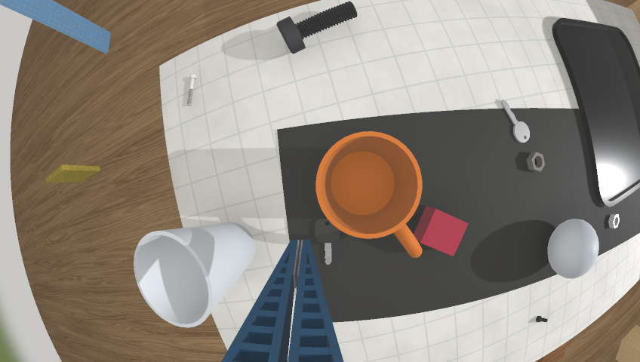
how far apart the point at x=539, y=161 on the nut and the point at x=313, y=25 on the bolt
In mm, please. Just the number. 281
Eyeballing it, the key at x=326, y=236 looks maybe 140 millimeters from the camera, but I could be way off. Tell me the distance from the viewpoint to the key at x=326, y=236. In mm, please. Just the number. 242
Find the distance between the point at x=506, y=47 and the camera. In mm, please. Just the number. 221
